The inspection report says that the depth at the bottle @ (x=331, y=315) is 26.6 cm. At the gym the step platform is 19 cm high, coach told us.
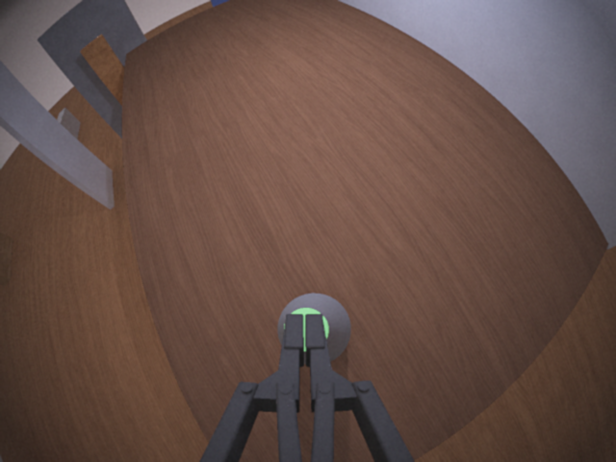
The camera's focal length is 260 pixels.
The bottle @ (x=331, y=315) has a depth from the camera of 26.6 cm.
